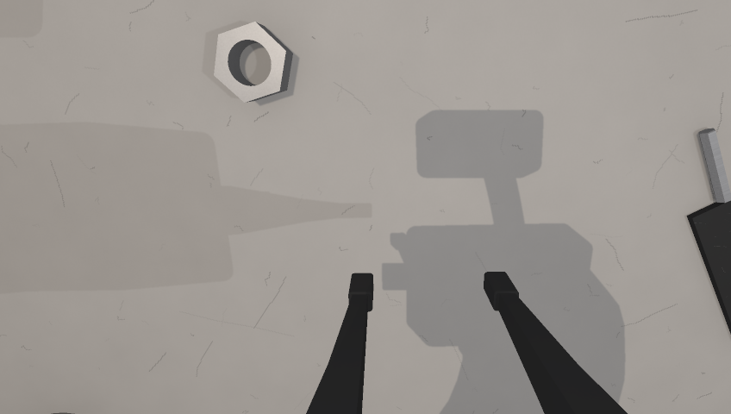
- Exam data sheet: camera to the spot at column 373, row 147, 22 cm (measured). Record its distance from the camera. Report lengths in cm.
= 22
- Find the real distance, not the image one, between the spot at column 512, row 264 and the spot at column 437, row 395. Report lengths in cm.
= 10
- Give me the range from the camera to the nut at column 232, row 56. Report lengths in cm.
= 20
